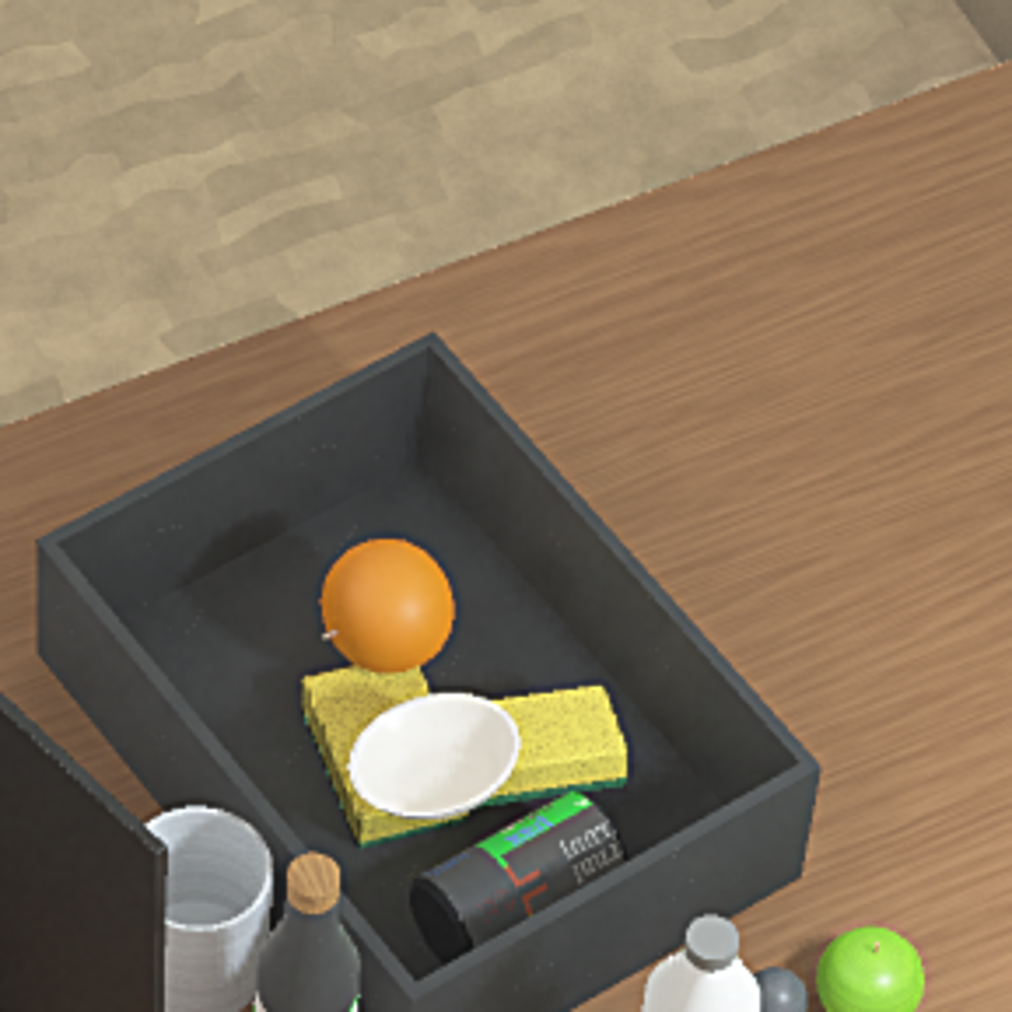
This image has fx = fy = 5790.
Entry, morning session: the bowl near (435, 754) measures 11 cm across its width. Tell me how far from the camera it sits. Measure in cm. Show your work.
Physical size: about 11.0 cm (from the question)
Edge pixels: (351, 756), (516, 756)
Apparent size = 516 - 351 = 165 px
Distance from the camera = focal length * physical size / apparent size = 5790 * 11.0 / 165 = 386.0 cm
